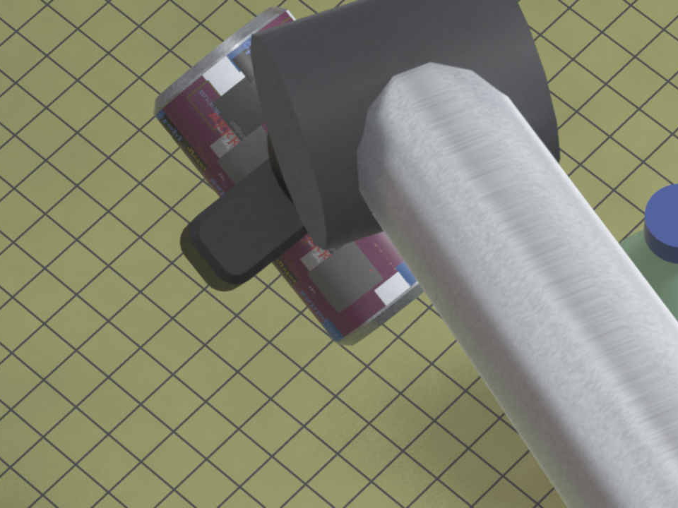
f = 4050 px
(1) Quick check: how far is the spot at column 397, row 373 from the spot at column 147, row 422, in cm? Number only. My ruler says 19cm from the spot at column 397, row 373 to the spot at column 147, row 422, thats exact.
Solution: 19
